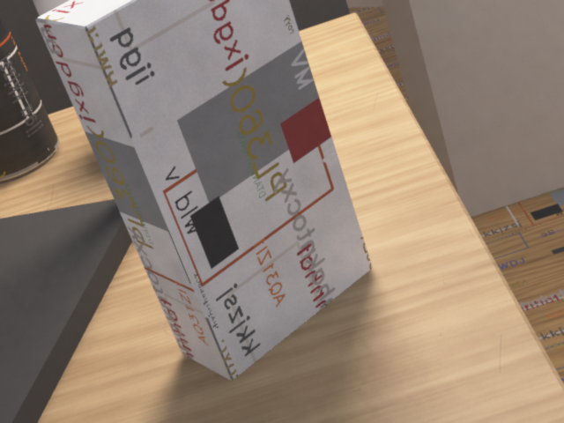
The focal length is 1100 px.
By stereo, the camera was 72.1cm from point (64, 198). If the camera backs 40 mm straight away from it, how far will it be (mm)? 761
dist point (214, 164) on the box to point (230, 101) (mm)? 27
